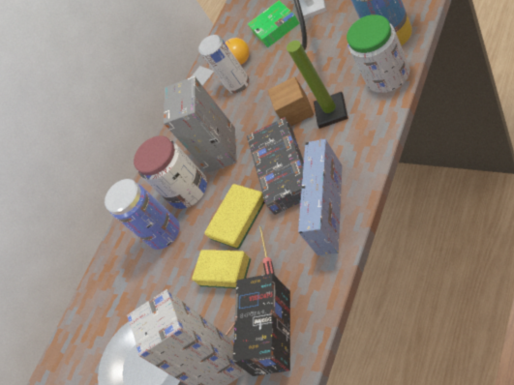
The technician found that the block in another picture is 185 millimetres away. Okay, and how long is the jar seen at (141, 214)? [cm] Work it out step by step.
Depth: about 127.8 cm
Edges: (112, 187), (171, 242)
Span in pixels = sqrt((171 - 112)^2 + (242 - 187)^2) = 81 px
Focal length: about 700 px
Real span = depth * span in pixels / focal length = 127.8 * 81 / 700 = 14.8 cm
